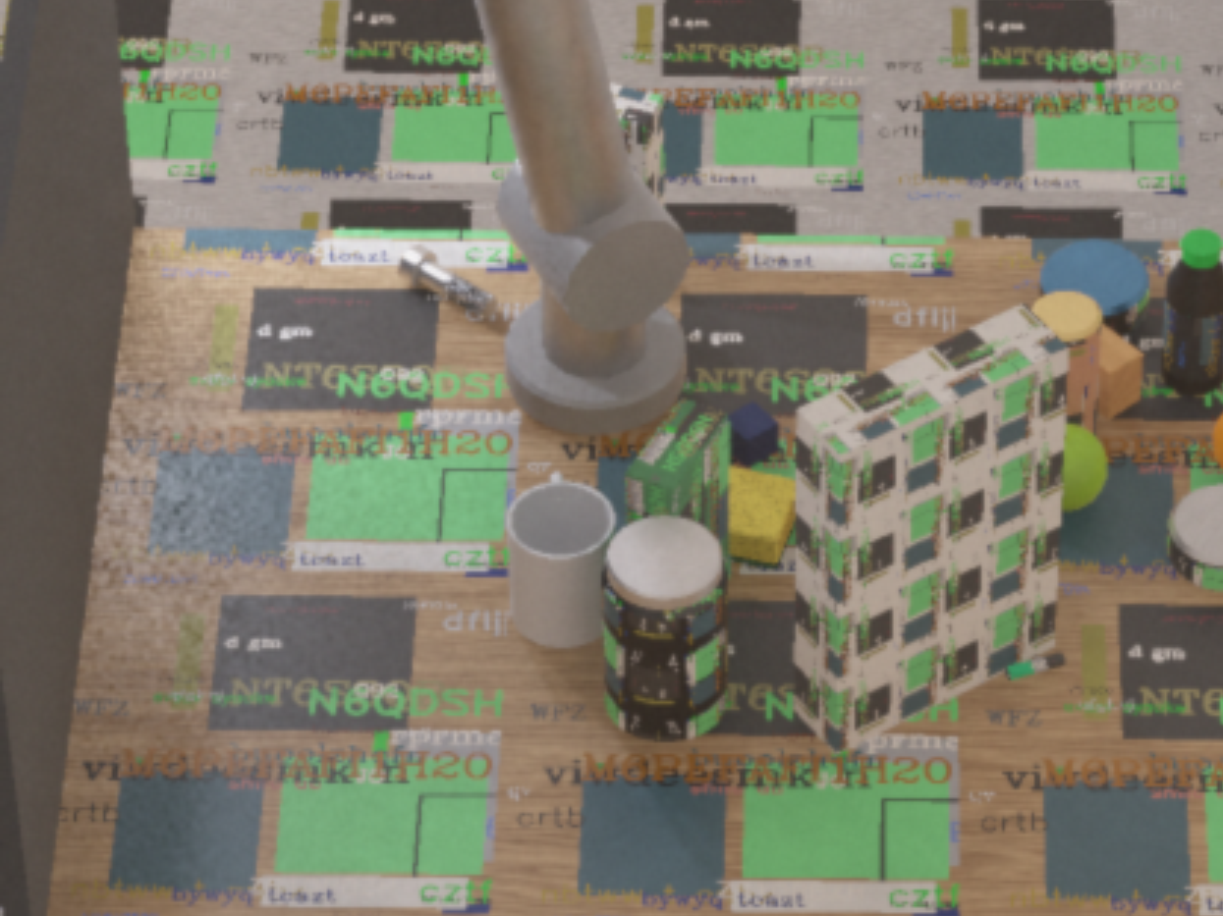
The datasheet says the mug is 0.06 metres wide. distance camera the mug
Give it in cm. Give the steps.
Real span = 6.0 cm (as stated)
Edges: (508, 561), (602, 561)
Span in the image = 602 - 508 = 94 px
Focal length ≈ 6310 px
Distance from the camera = focal length · real span / span in the image = 6310 · 6.0 / 94 = 402.8 cm
